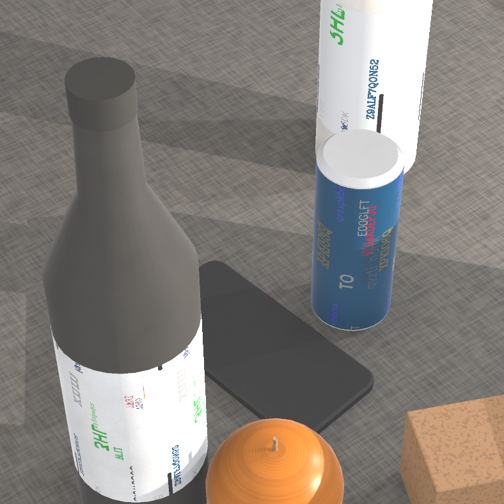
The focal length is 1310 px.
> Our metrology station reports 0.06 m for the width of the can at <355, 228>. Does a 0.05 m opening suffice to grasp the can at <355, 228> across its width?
no
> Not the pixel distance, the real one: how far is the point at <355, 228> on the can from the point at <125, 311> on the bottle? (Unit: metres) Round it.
0.25
